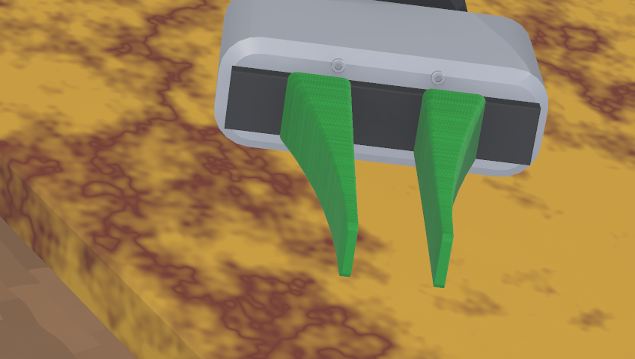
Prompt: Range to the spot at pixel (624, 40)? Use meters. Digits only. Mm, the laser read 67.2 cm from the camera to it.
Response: 0.672

